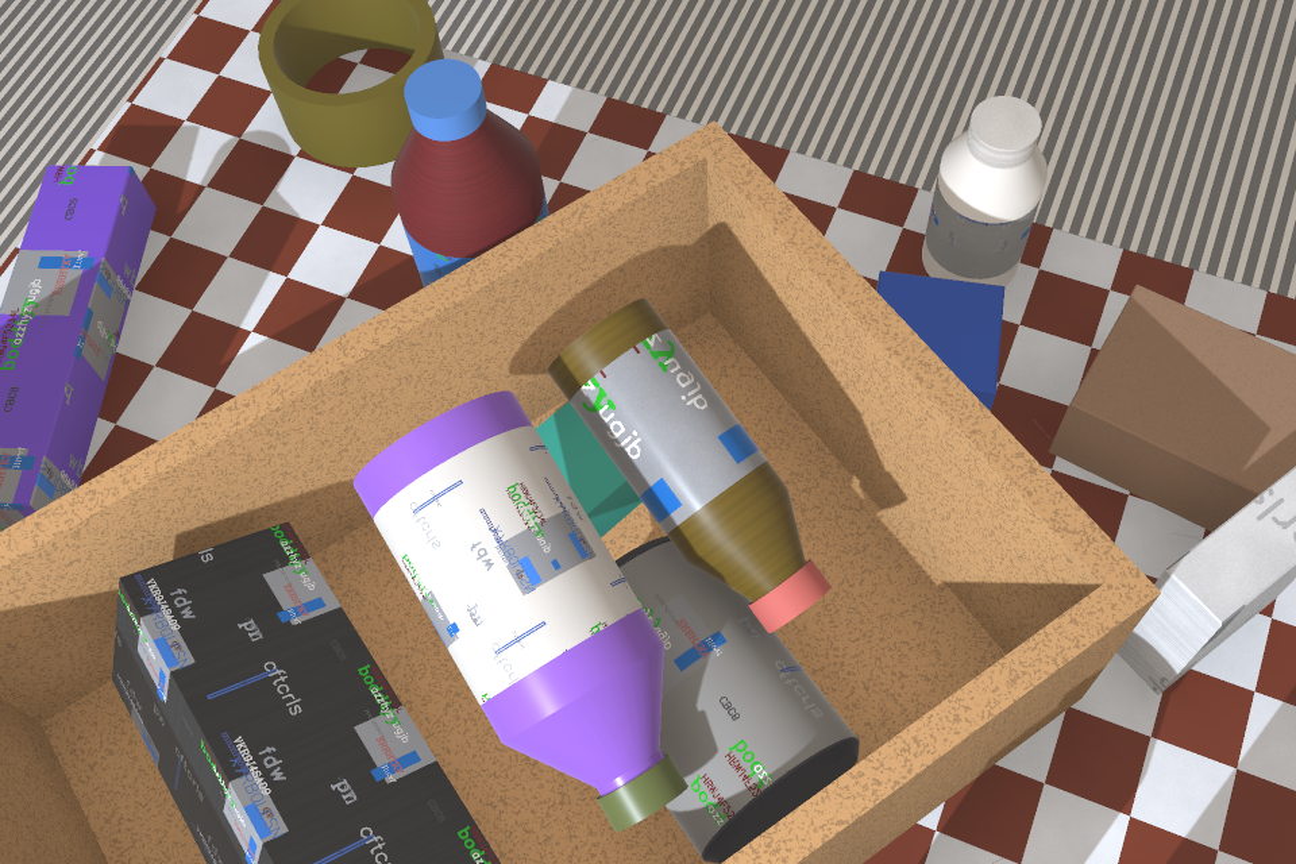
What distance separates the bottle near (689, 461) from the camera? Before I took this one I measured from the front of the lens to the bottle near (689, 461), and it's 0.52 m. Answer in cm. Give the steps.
Distance from the camera = 52.0 cm, as given
Answer: 52.0 cm
